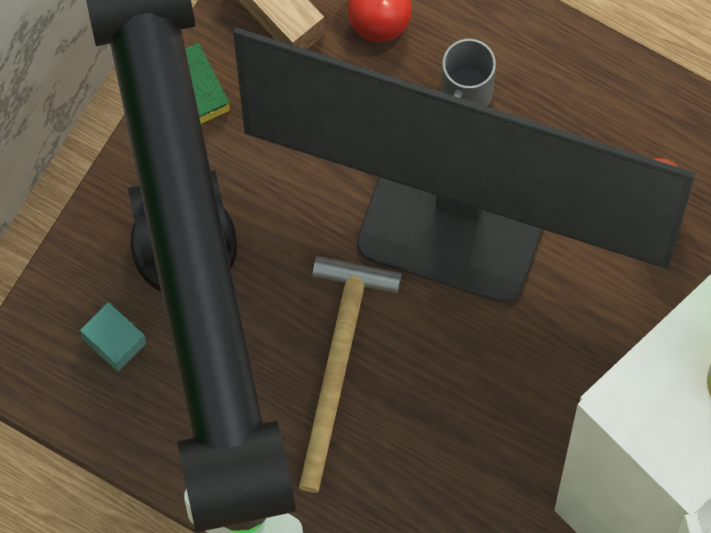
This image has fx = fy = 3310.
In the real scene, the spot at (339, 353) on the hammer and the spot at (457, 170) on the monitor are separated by 29 centimetres, point to point.
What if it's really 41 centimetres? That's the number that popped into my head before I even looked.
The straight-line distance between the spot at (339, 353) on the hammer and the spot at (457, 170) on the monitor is 29 centimetres.
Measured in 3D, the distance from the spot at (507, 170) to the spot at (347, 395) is 39 centimetres.
